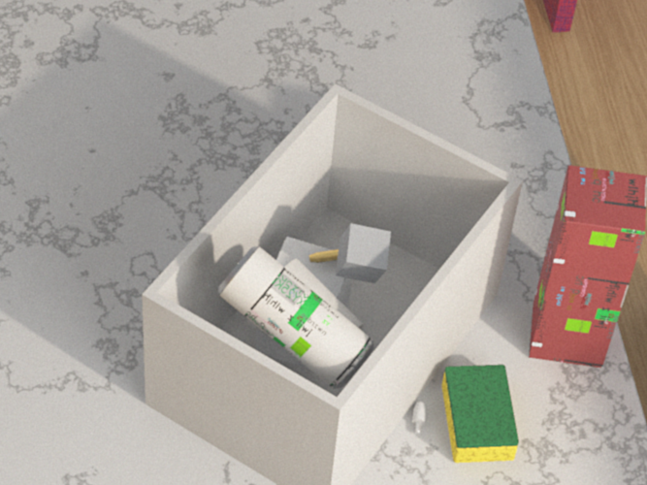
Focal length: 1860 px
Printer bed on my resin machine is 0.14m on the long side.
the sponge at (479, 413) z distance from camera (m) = 1.68
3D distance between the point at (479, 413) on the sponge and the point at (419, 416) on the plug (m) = 0.06
